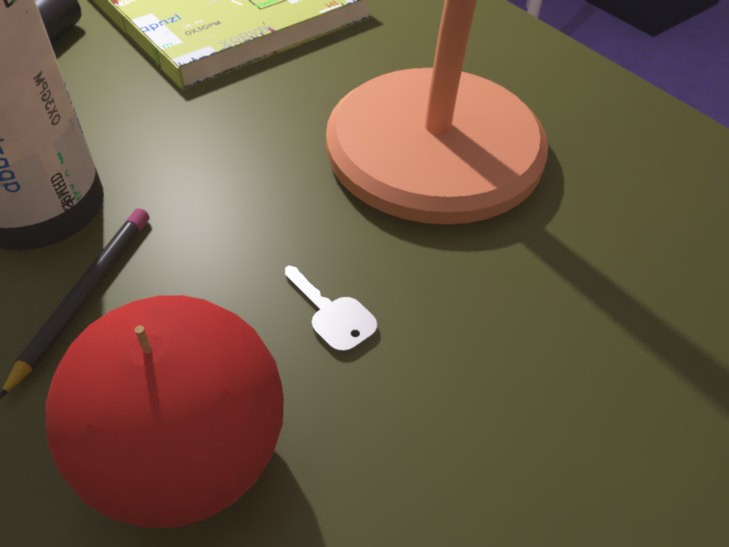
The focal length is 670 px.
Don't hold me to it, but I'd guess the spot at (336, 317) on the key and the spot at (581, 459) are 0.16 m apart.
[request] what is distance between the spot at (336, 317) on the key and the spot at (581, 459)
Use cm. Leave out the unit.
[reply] 11
